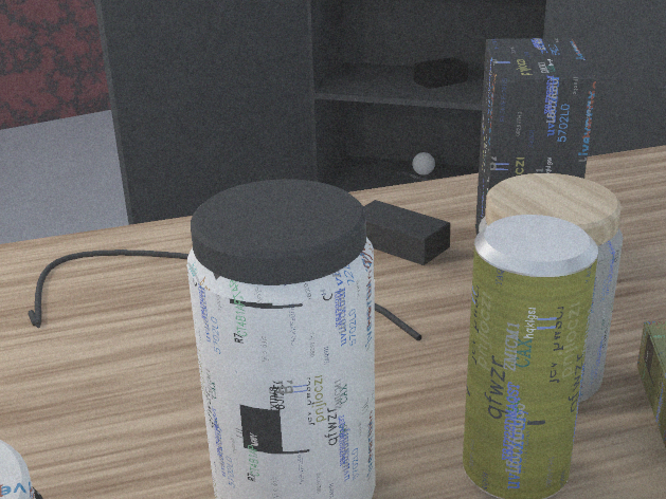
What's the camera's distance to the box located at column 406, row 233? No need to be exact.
Estimated at 25 inches.
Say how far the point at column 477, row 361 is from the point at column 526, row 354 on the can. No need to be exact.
The distance is about 1 inch.
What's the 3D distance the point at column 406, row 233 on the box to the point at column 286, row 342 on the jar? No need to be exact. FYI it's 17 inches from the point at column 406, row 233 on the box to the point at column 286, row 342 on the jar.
I get 17 inches.
